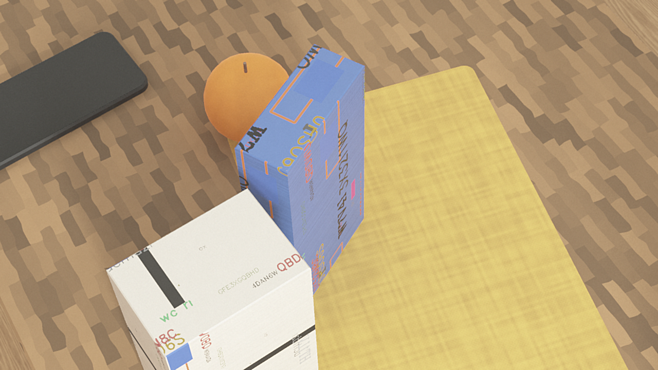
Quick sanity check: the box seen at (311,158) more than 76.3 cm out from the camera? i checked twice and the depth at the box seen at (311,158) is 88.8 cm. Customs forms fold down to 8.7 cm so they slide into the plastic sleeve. yes
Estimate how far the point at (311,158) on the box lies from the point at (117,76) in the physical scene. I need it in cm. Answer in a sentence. It comes to 38.1 cm.
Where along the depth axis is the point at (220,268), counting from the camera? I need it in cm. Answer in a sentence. It's 82.3 cm away.
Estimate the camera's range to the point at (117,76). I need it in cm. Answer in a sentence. It's 119.4 cm away.
